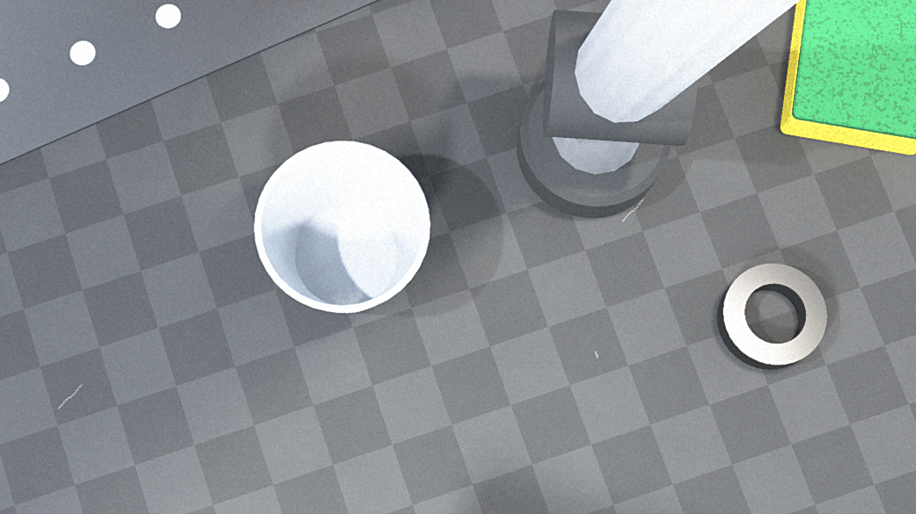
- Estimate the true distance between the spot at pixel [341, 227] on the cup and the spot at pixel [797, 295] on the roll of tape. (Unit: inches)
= 9.5
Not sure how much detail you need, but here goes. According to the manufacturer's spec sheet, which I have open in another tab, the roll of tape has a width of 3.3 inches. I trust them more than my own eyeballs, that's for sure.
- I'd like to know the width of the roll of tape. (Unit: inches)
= 3.3
